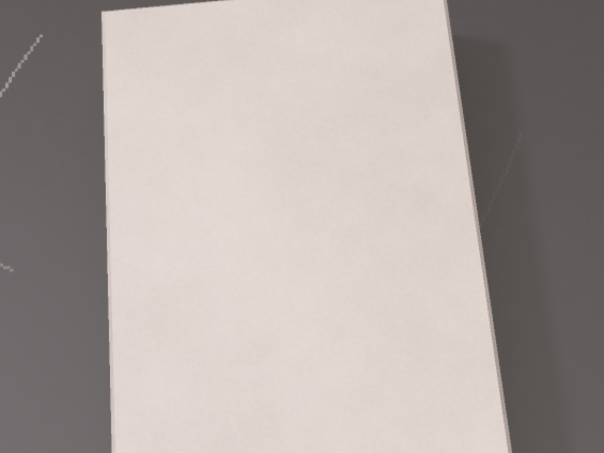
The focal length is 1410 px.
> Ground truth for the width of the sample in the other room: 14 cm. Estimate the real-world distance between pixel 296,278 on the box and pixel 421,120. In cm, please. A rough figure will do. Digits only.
4
